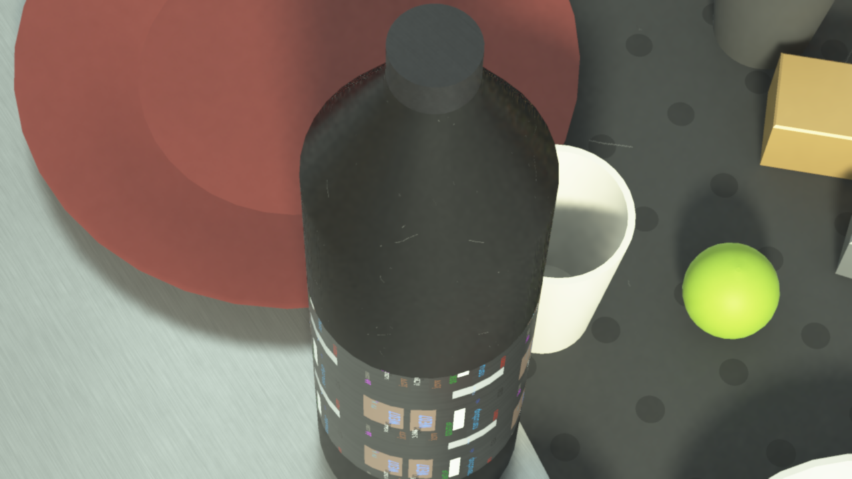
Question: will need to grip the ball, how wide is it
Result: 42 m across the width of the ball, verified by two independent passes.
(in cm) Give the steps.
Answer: 42 m can't be right, so I'll go by the picture.
Depth ≈ 88.8 cm
Opposite edges: (687, 269), (773, 312)
Apparent size = √((773 − 687)² + (312 − 269)²) = 96 px
Focal length ≈ 2020 px
True size = depth × apparent size / focal length = 88.8 × 96 / 2020 = 4.2 cm
